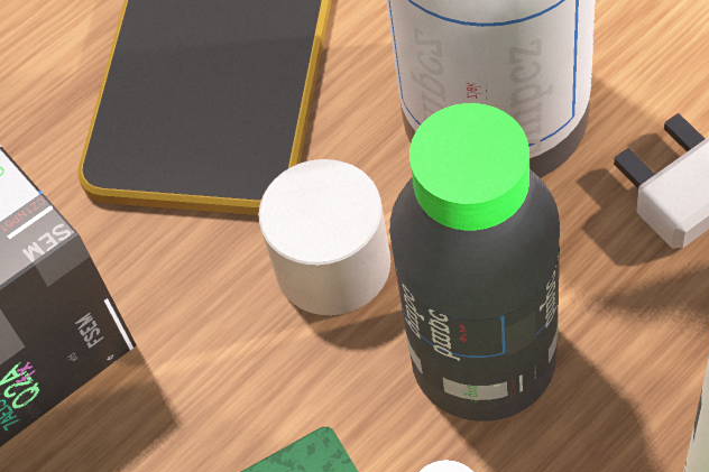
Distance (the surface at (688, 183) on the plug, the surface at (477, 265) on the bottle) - 12.3 cm
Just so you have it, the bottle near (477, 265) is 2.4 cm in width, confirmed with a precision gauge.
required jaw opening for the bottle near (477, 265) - 2.4 cm
